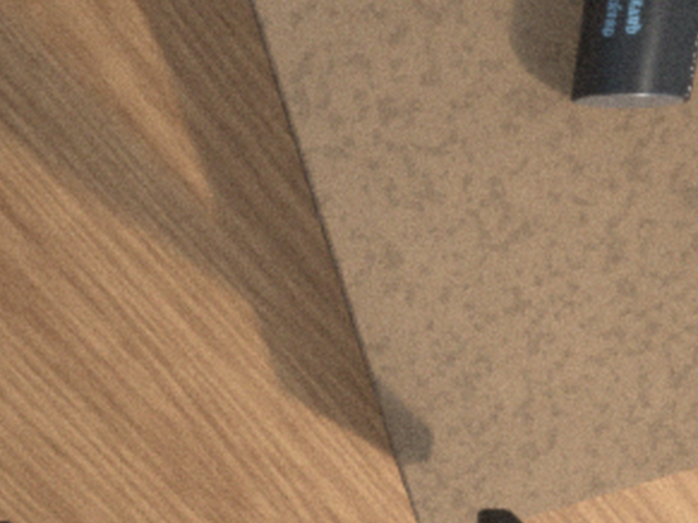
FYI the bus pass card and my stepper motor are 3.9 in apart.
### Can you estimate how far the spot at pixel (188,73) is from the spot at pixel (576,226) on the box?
Roughly 4.4 in.

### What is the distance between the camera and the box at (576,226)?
Roughly 5.5 in.

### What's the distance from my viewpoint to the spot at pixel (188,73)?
Roughly 6.9 in.

